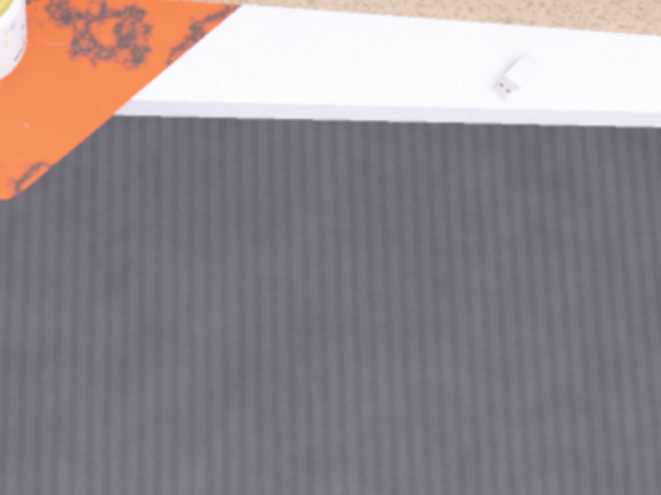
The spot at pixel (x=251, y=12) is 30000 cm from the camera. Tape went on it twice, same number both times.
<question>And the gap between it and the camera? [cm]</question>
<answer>It looks closer to 115.5 cm, so I'd double-check that 30000 cm.</answer>
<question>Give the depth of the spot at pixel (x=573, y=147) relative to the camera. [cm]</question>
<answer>186.1 cm</answer>
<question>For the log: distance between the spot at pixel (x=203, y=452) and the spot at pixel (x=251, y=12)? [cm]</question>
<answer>65.7 cm</answer>
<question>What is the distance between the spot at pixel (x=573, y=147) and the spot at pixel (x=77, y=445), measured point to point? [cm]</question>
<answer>58.6 cm</answer>
